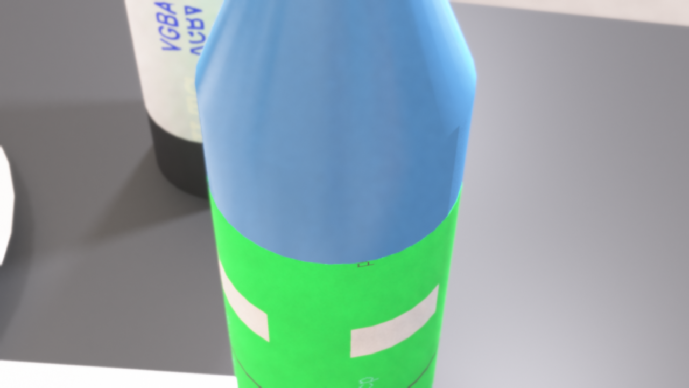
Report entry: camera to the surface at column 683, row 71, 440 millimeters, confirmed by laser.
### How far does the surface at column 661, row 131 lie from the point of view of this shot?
414 millimeters

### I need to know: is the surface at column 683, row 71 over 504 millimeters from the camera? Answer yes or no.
No

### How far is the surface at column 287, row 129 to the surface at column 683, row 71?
304 millimeters

